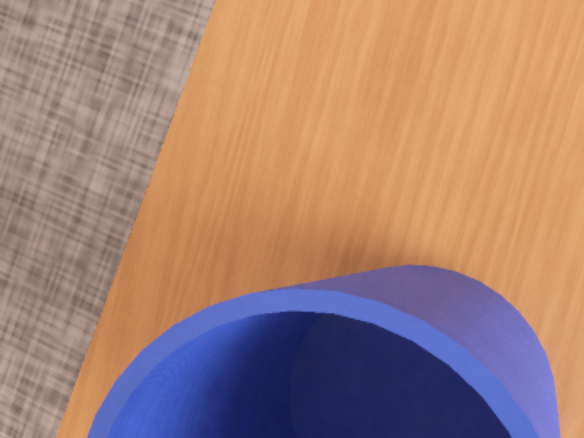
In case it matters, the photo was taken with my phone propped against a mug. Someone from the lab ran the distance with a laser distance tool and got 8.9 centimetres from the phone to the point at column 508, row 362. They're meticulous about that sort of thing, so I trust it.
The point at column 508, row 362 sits 8.9 centimetres from the camera.
